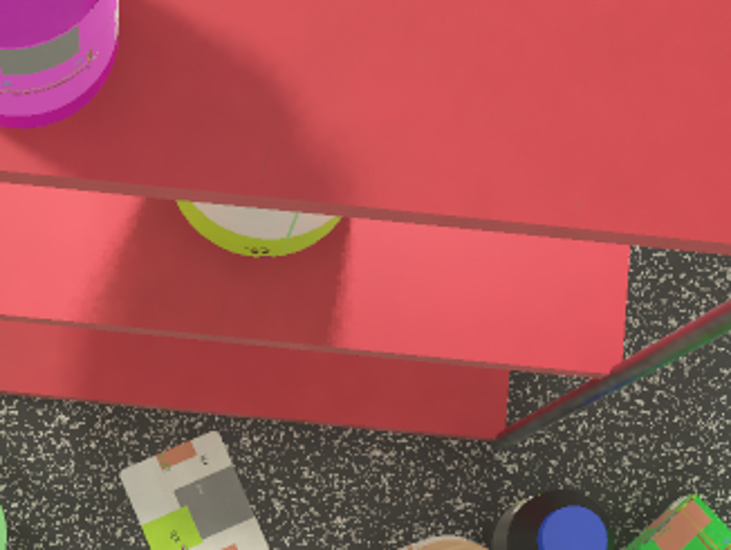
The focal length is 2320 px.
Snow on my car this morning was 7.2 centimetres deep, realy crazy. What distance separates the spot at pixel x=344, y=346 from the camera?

Roughly 88.1 centimetres

